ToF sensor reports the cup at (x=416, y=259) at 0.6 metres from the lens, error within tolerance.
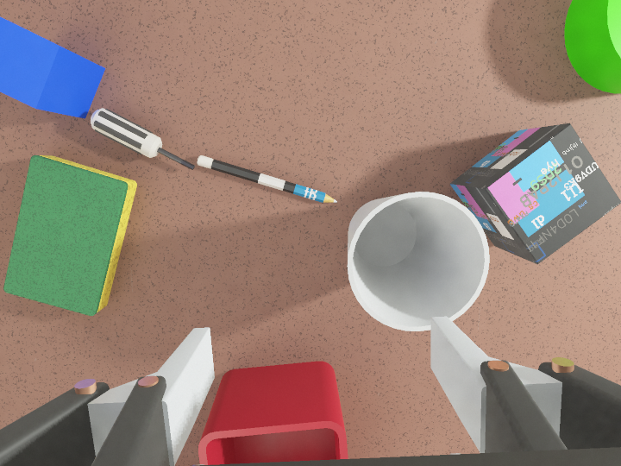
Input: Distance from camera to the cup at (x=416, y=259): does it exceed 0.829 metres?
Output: No
